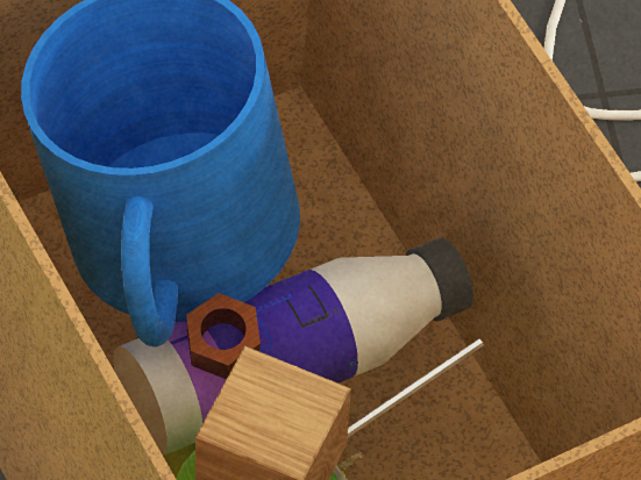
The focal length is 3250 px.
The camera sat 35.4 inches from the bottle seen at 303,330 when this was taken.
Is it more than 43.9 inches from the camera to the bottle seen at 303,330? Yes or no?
No
